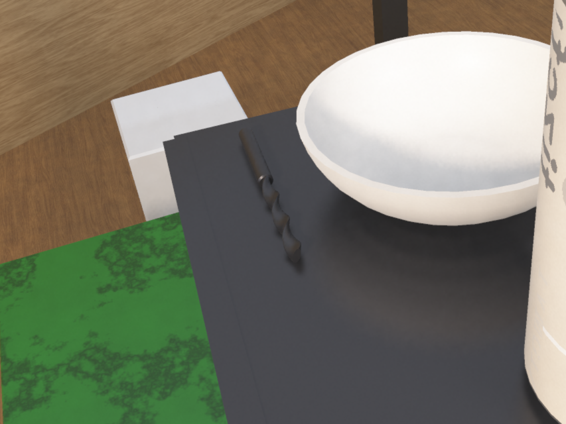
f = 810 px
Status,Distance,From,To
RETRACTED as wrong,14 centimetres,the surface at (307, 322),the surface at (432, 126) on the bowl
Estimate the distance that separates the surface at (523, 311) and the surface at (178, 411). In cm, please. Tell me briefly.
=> Looks like 42.8 centimetres.
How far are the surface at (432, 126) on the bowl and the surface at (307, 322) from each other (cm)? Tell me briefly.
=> I'd say 11.4 centimetres.
